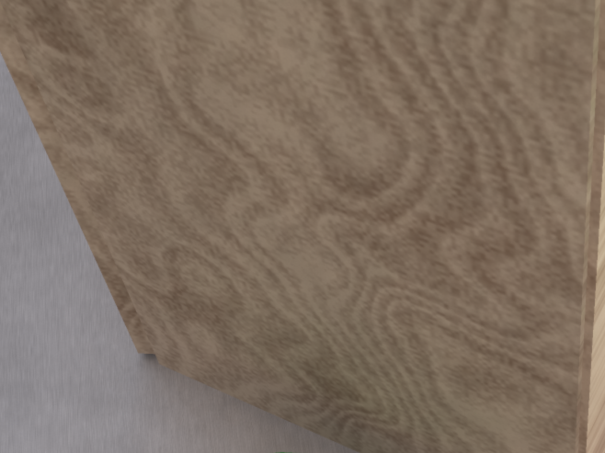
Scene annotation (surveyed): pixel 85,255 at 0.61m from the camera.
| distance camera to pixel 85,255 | 0.61m |
